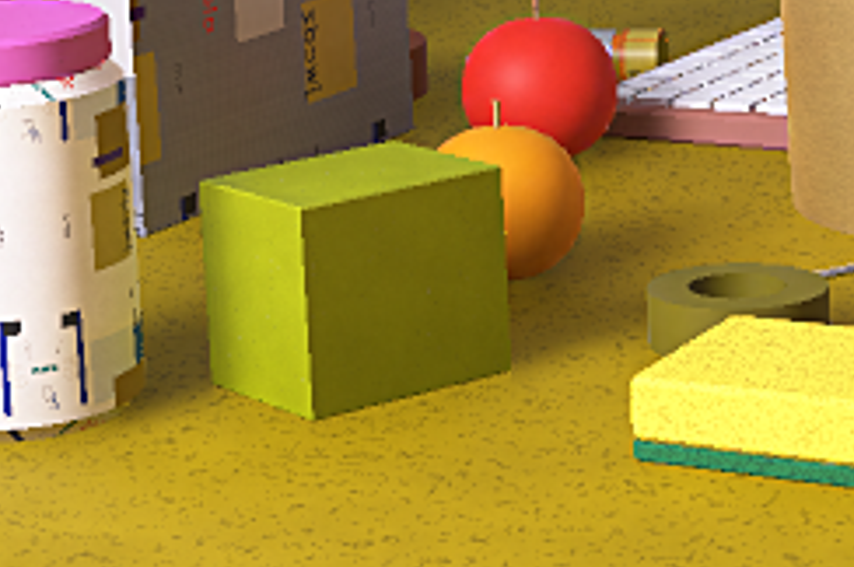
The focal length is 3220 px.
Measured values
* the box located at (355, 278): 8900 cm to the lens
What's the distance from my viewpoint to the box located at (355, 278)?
About 100.4 cm, going by the photo. Is 8900 cm a typo?
